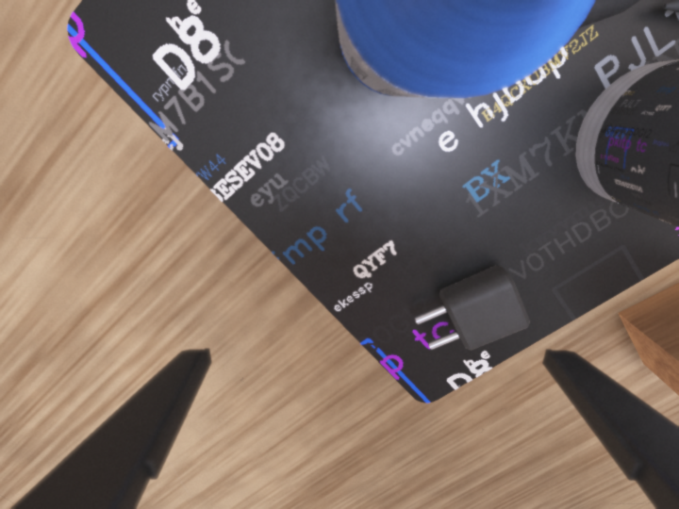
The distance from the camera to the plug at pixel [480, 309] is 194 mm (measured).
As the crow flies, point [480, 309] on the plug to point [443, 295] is 20 mm.
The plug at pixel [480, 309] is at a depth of 194 mm.
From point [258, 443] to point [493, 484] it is 172 mm.
